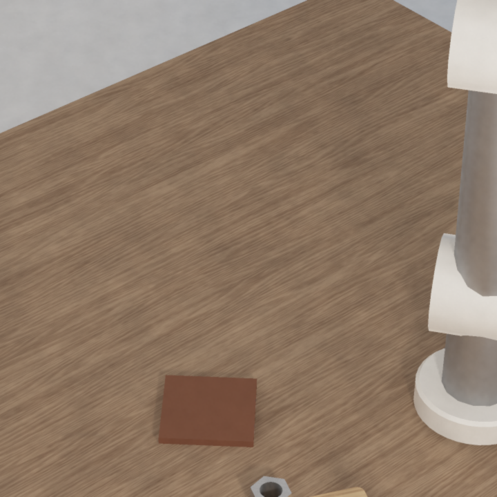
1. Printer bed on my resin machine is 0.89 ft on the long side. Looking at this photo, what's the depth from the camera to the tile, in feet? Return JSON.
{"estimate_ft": 7}
